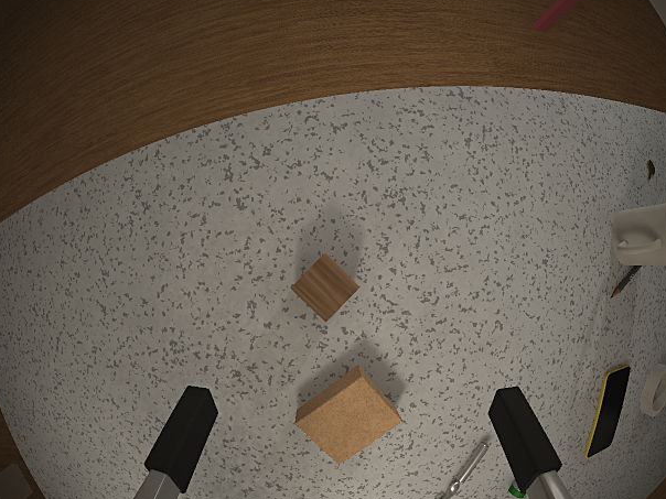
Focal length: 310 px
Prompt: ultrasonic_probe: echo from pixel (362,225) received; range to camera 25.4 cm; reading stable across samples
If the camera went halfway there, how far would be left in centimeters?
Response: That comes to 12.7 cm.

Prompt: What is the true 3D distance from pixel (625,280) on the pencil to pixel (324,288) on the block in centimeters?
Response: I get 37.8 cm.

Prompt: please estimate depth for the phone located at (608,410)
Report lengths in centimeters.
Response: It's 25.1 cm away.

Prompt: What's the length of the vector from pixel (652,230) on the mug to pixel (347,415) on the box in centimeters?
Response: 37.4 cm

